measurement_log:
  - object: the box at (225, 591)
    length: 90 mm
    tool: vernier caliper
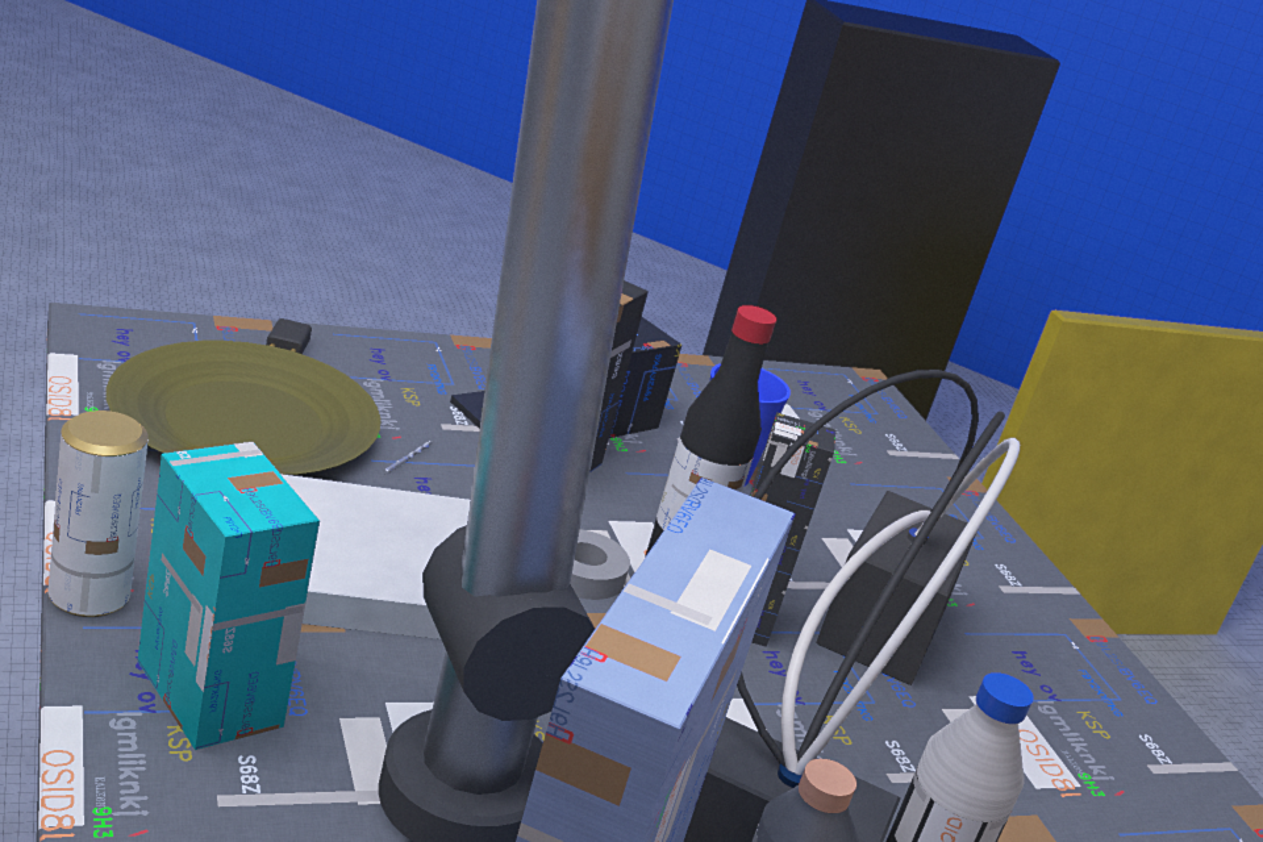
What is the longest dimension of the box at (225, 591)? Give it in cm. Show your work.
True size ≈ 9.0 cm (as stated)
Answer: 9.0 cm
